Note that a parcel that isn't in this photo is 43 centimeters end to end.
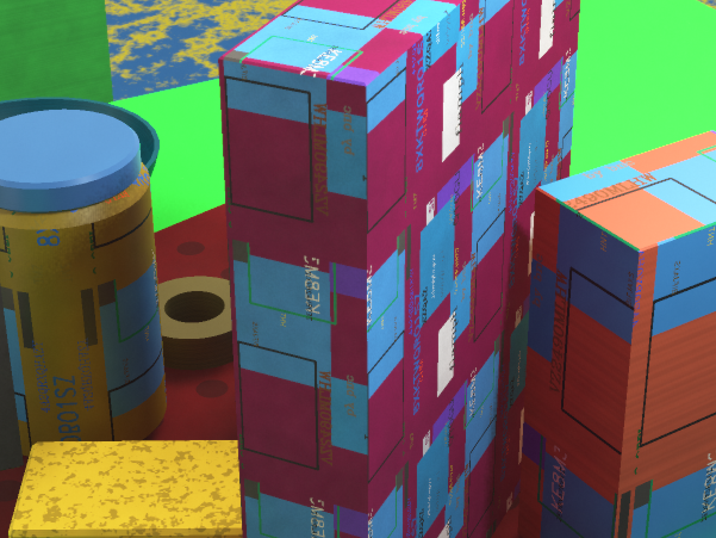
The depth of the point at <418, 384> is 61 centimeters.
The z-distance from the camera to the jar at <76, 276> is 74 centimeters.
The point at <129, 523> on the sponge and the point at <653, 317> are 23 centimeters apart.
